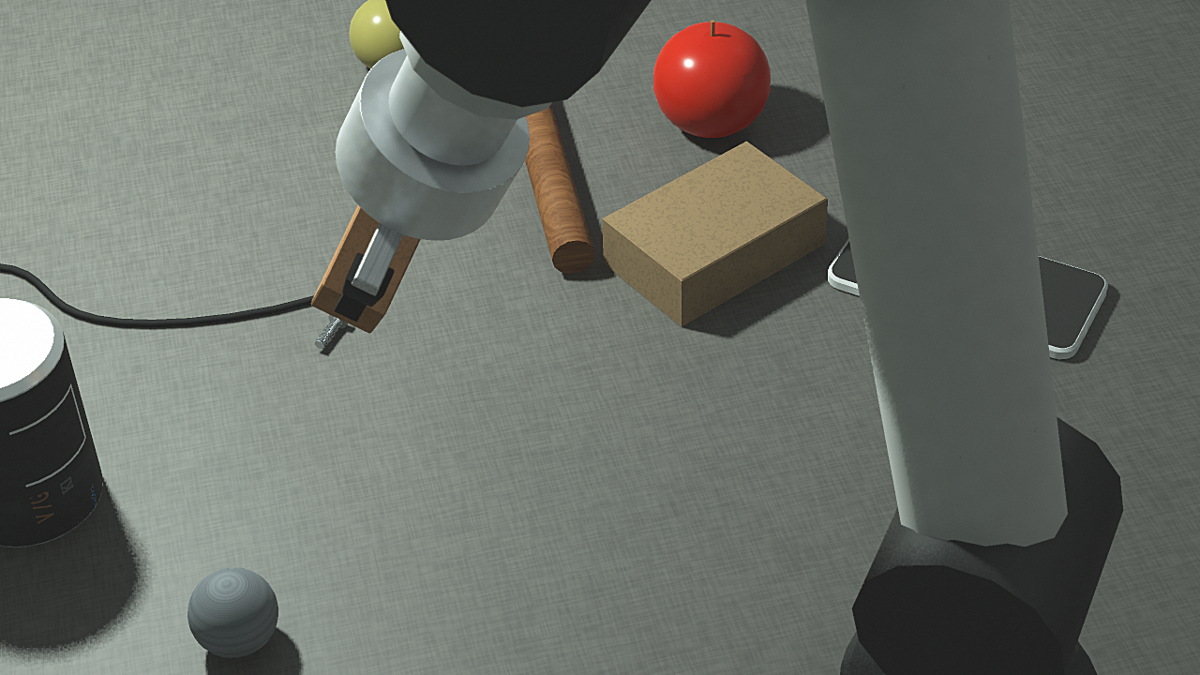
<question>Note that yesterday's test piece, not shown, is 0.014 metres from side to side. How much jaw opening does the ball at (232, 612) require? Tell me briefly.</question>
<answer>That'd be about 0.042 metres.</answer>
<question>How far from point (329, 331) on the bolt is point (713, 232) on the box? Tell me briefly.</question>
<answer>0.22 metres or so.</answer>
